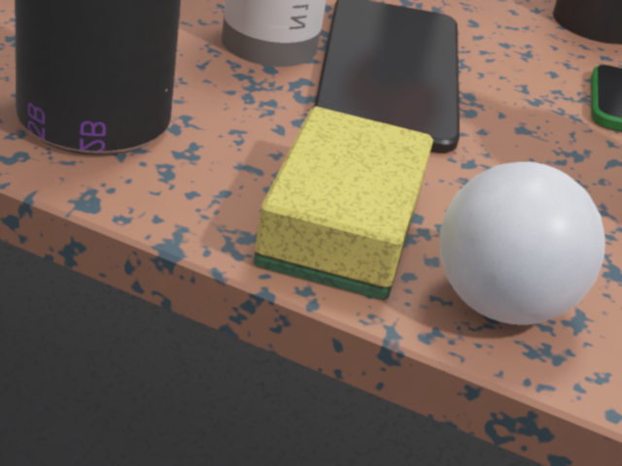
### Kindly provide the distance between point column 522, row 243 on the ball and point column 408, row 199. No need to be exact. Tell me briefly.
Just about 0.06 meters.

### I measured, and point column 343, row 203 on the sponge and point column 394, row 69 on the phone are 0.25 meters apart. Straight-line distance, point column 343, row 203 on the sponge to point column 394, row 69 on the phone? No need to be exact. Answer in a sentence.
I get 0.25 meters.

